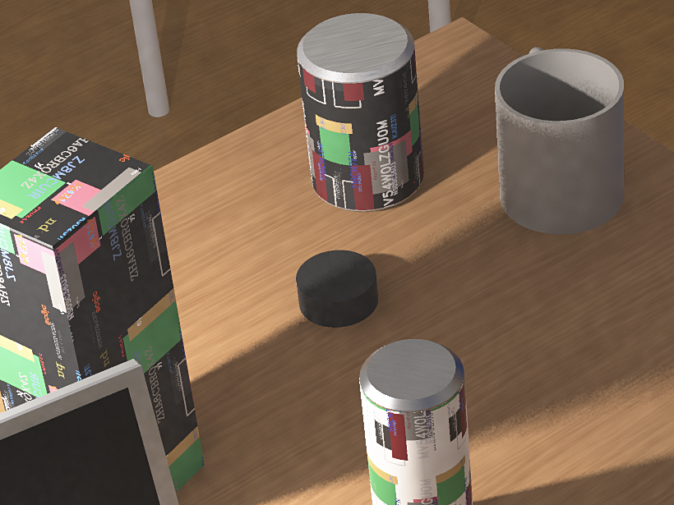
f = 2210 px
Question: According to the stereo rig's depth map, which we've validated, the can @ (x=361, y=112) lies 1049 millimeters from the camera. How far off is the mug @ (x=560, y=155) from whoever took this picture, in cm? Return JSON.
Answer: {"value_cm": 103.5}

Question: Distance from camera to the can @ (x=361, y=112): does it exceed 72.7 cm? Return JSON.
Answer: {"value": true}

